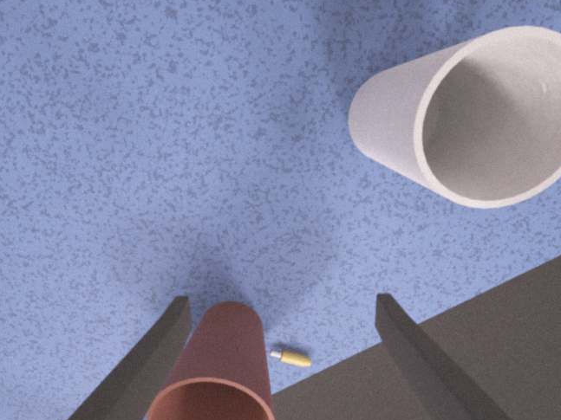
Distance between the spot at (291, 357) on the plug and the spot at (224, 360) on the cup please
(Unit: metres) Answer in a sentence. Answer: Measured in 3D, the distance from the spot at (291, 357) on the plug to the spot at (224, 360) on the cup is 0.103 m.
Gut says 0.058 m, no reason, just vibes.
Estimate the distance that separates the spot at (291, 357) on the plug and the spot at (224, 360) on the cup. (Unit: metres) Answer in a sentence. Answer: Between the spot at (291, 357) on the plug and the spot at (224, 360) on the cup, the distance is 0.103 m.
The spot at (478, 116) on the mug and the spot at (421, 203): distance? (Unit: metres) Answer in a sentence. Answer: The straight-line distance between the spot at (478, 116) on the mug and the spot at (421, 203) is 0.083 m.
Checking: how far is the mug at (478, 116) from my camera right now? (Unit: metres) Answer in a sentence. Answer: The depth at the mug at (478, 116) is 0.175 m.
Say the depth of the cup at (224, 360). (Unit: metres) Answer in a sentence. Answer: Seen from the camera, the cup at (224, 360) lies at a depth of 0.196 m.
